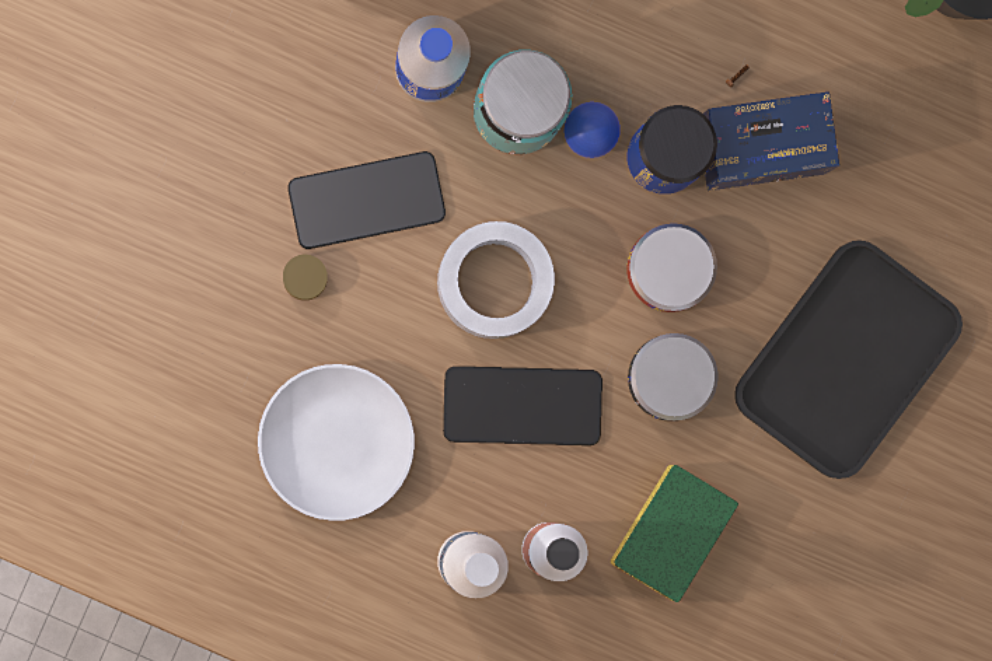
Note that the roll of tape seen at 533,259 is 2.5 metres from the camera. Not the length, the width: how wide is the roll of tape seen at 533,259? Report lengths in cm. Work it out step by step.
Distance from the camera = 250.0 cm (given)
Edges: (453, 322), (537, 238)
Apparent size = √((537 - 453)² + (322 - 238)²) = 119 px
Focal length ≈ 2730 px
True size = distance from the camera · apparent size / focal length = 250.0 · 119 / 2730 = 10.9 cm
